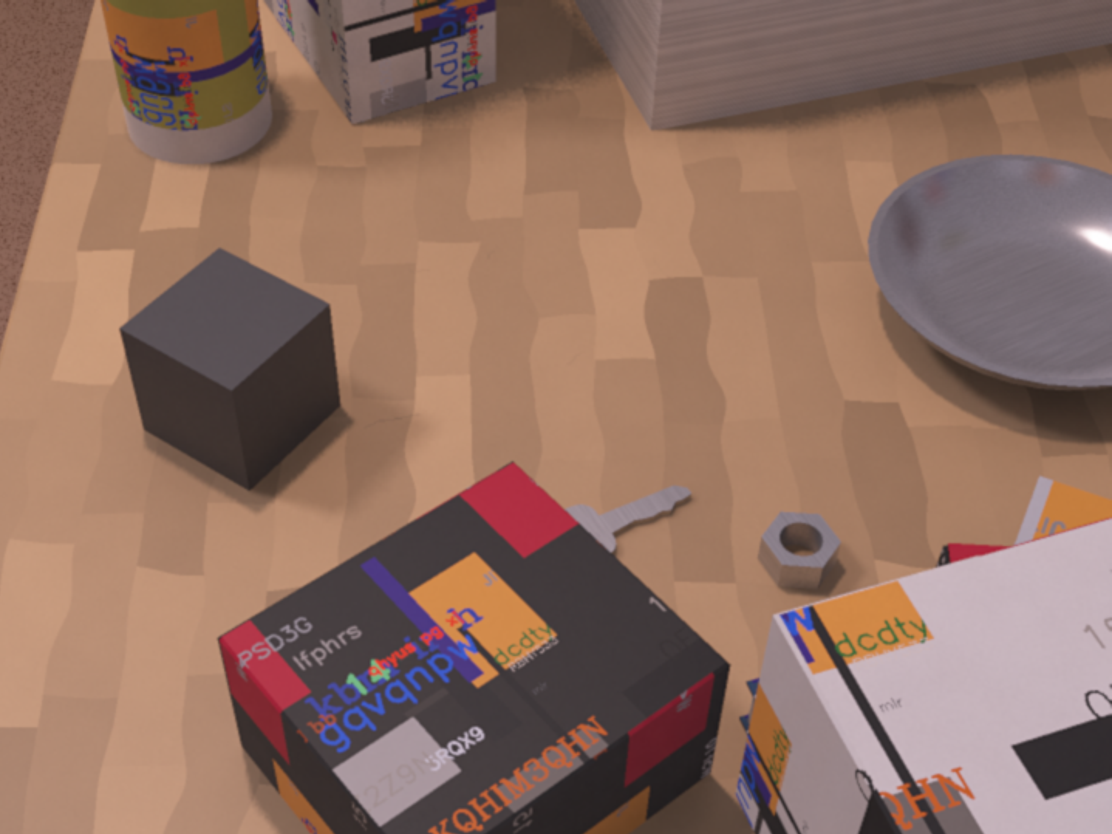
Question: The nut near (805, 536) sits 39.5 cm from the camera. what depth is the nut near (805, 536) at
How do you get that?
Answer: Distance from the camera ≈ 39.5 cm, as given
There's nothing to calculate: the depth is 39.5 cm.
